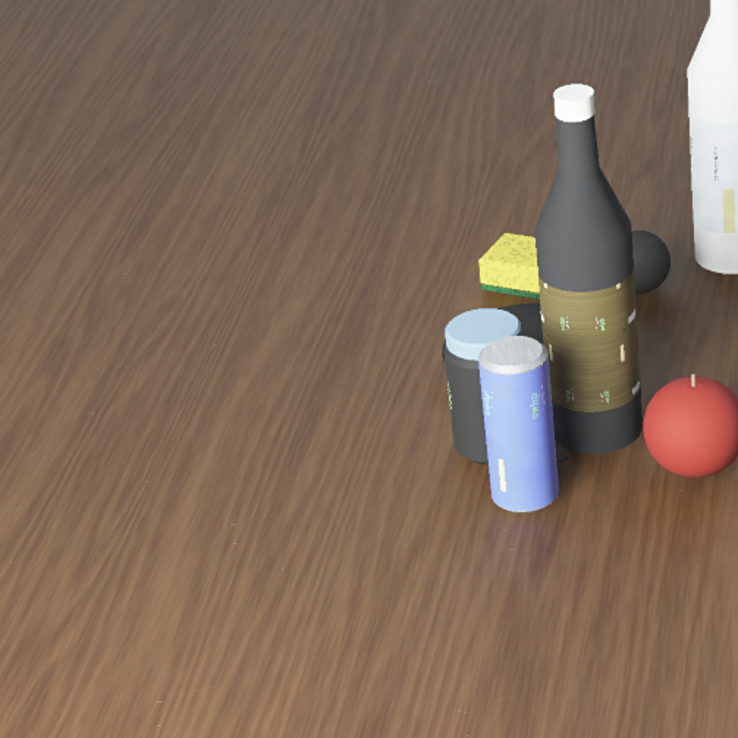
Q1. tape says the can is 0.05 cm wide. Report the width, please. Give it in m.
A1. I think there's been a mix-up: it looks like 0.05 m, not 0.05 cm.

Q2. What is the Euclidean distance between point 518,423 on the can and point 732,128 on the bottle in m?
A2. approximately 0.42 m

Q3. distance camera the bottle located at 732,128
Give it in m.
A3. approximately 2.01 m

